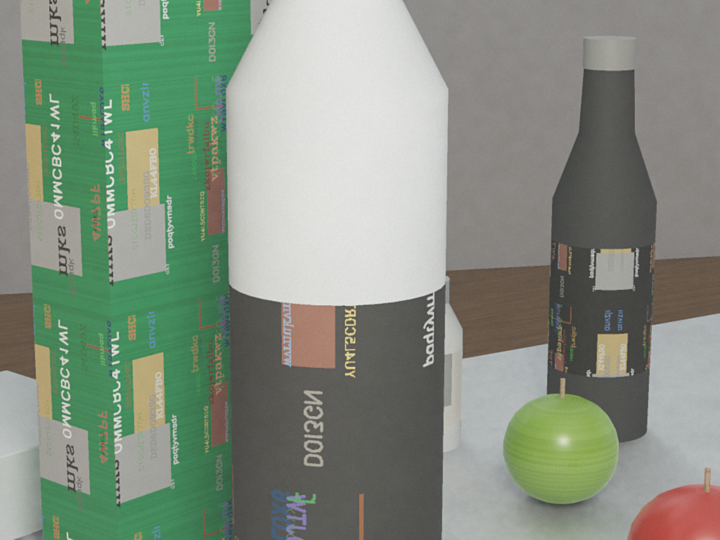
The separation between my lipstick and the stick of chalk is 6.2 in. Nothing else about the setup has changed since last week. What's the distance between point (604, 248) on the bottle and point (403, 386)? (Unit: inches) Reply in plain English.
They're about 12.3 in apart.

